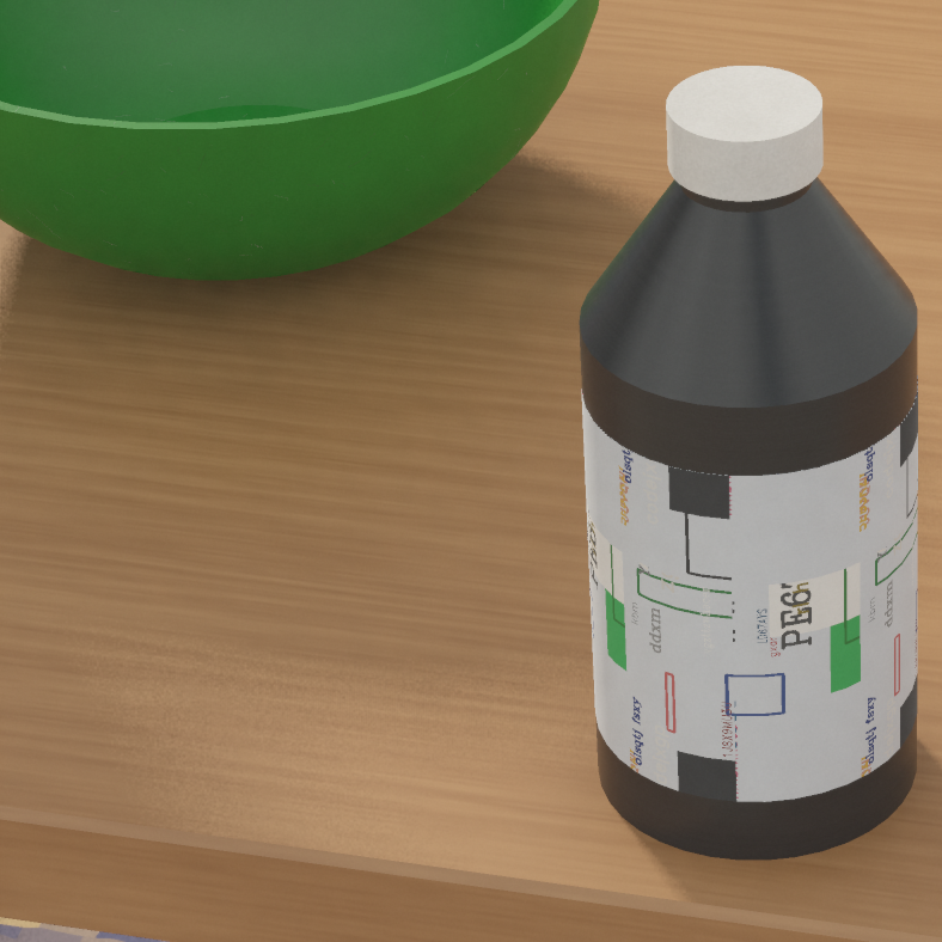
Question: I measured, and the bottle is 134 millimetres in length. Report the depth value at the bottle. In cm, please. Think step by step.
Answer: True size ≈ 13.4 cm (given)
Endpoints: (748, 66), (748, 860)
Apparent size = 860 - 66 = 794 px
Focal length ≈ 4910 px
Depth = focal length · true size / apparent size = 4910 · 13.4 / 794 = 82.9 cm
